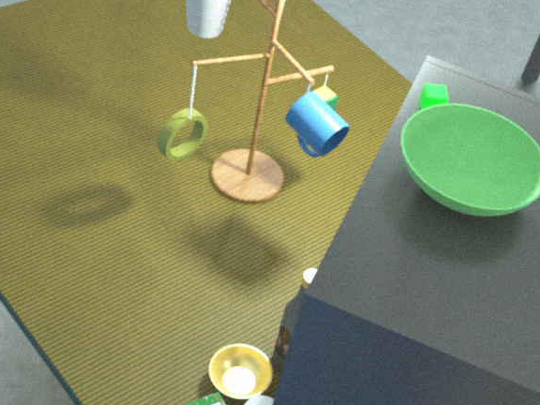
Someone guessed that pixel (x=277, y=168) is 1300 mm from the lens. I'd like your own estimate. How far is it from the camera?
Estimated at 1852 mm.

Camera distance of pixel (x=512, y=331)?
The depth is 969 mm.

